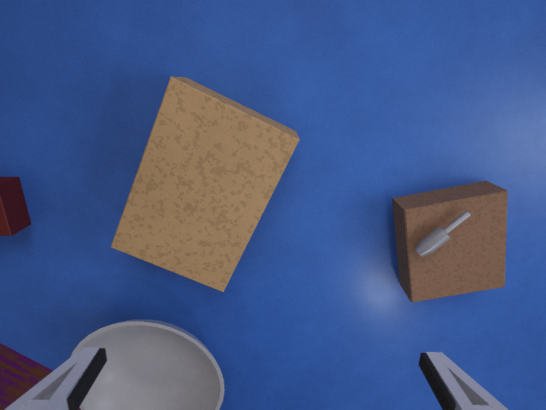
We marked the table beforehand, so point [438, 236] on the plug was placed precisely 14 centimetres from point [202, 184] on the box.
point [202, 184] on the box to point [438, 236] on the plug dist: 14 centimetres.
